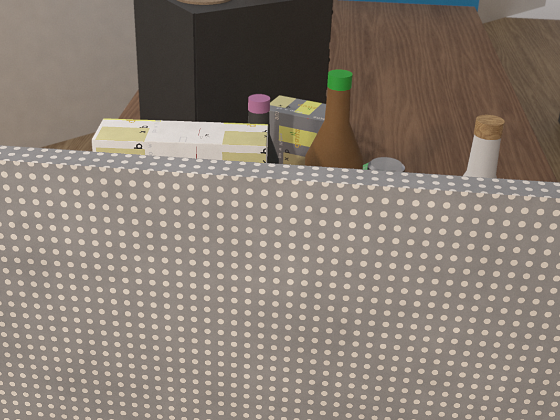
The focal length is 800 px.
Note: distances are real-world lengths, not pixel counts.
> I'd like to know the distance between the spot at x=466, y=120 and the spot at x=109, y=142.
About 39.4 inches apart.
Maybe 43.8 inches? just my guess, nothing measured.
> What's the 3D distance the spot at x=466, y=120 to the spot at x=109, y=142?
I get 39.4 inches.
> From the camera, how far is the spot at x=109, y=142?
Close to 33 inches.
